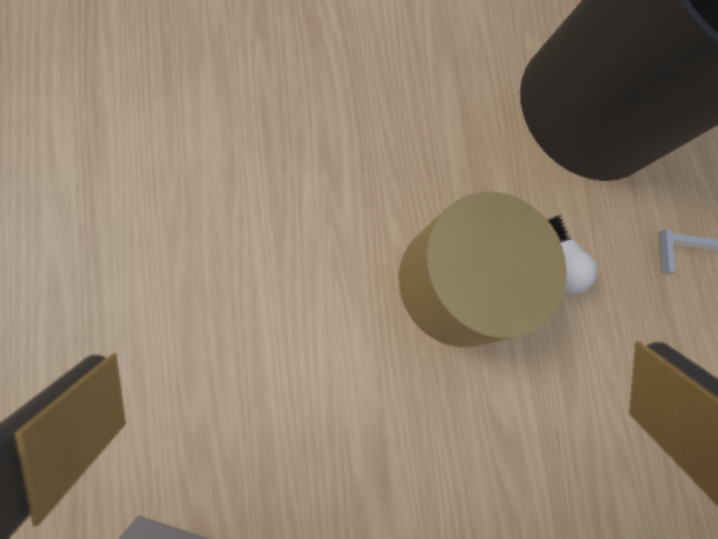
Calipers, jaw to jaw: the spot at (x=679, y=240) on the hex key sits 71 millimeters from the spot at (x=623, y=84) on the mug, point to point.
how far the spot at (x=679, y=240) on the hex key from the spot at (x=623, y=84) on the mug 71 millimeters
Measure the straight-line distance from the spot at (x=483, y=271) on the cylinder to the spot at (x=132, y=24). 136 millimeters
